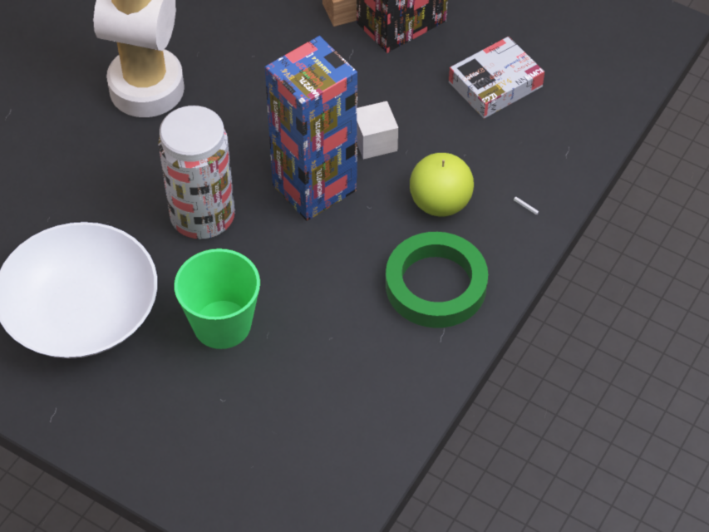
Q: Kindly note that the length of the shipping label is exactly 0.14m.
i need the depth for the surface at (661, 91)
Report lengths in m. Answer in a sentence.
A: That's 1.86m.
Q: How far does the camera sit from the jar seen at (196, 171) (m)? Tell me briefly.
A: 1.63m.
